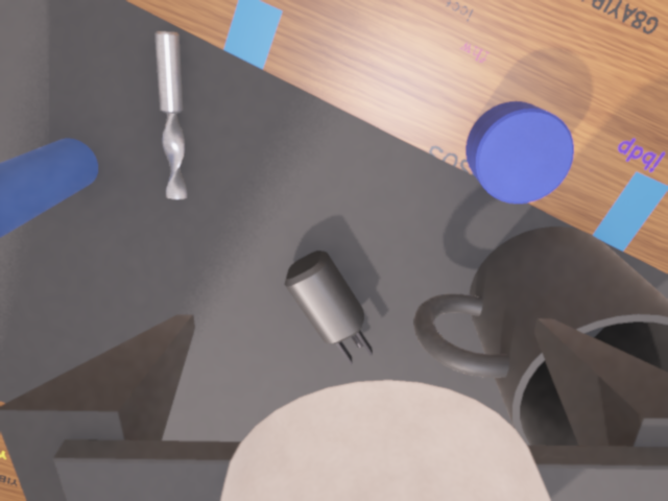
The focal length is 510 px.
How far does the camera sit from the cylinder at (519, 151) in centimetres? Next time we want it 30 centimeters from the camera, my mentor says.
22 centimeters

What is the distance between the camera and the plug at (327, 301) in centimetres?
26 centimeters

